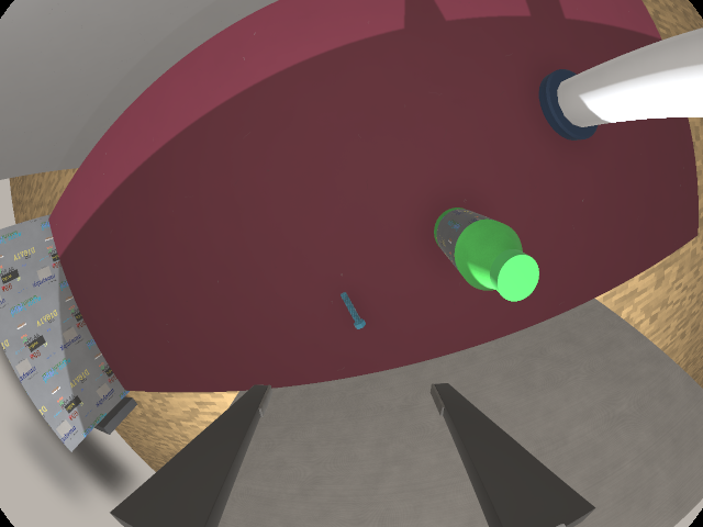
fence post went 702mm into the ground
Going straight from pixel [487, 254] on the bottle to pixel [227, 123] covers 309mm.
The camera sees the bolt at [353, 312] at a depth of 311mm.
